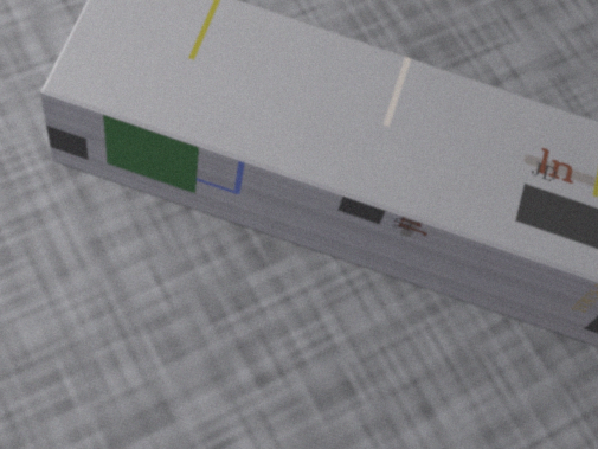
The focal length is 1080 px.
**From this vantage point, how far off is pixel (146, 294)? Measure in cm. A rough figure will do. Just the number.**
29

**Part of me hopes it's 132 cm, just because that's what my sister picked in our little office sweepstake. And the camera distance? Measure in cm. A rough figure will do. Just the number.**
29

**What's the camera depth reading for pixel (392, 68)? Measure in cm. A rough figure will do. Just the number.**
28

